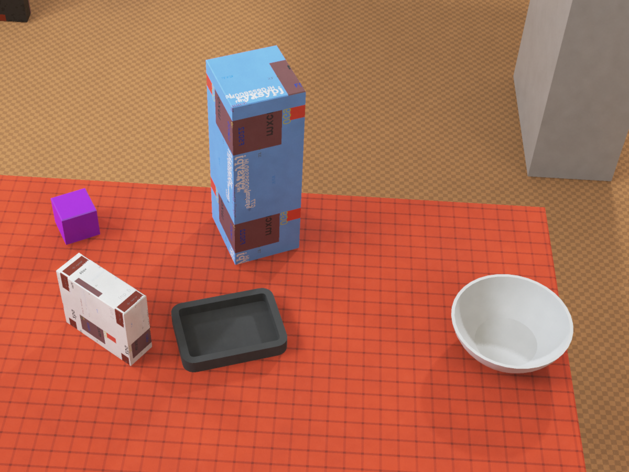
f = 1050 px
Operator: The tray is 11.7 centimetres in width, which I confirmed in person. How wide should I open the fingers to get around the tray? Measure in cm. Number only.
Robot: 11.7
